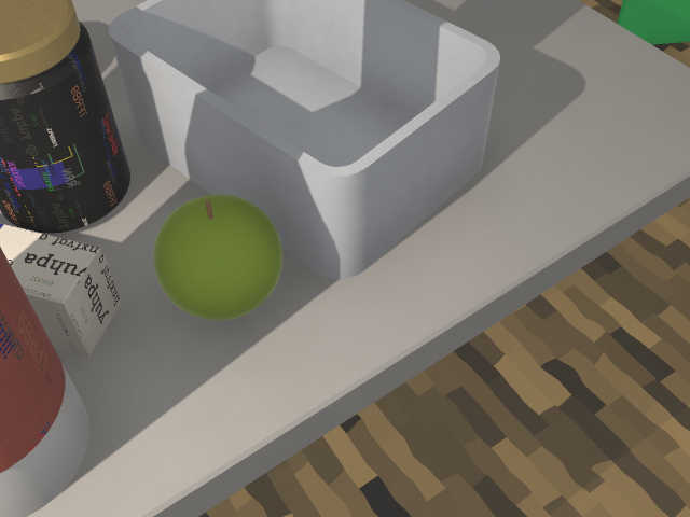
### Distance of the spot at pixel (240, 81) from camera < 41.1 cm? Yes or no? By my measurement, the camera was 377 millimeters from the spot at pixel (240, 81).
yes

